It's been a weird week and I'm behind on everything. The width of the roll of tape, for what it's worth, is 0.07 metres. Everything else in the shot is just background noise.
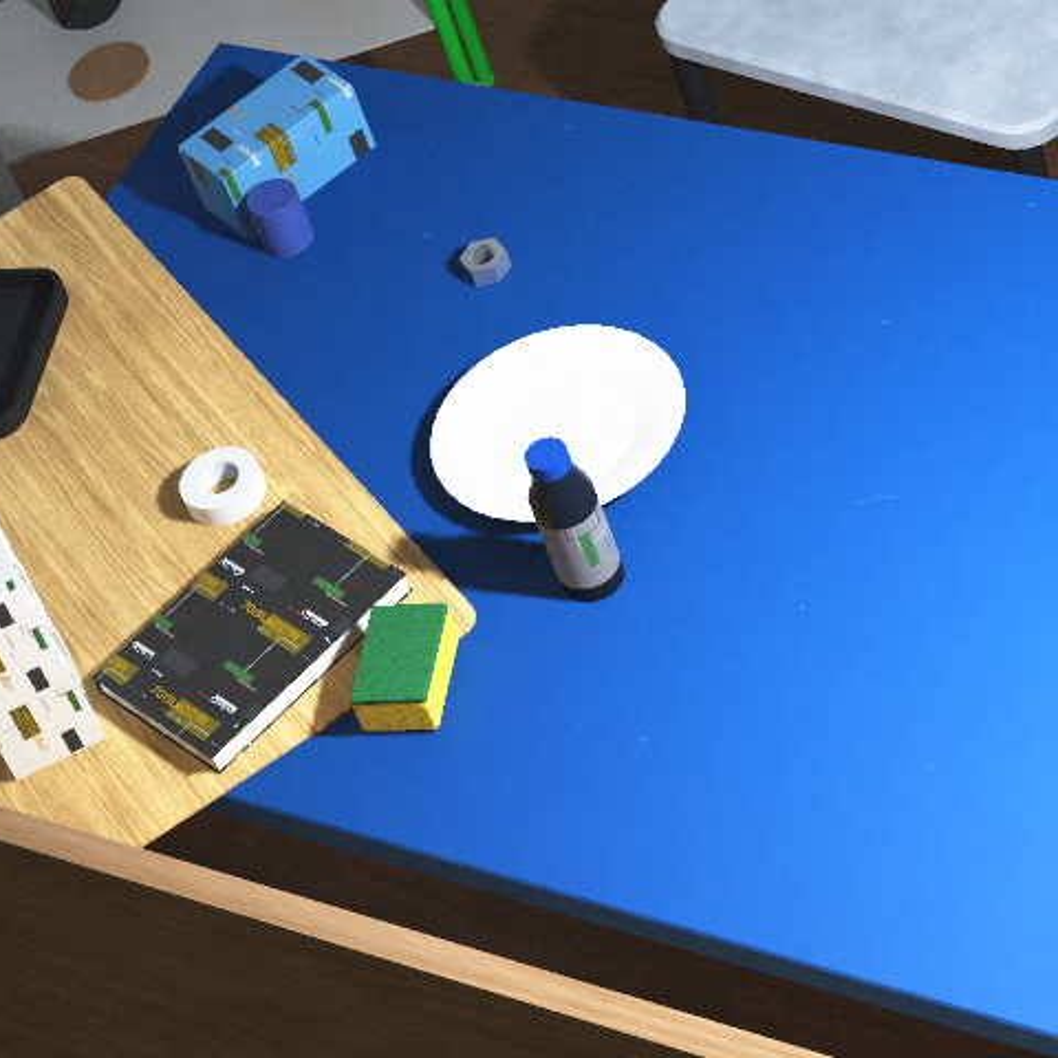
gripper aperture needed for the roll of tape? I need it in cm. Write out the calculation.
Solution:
Actual span ≈ 7.0 cm (from the question)
There's nothing to calculate: the width is 7.0 cm.
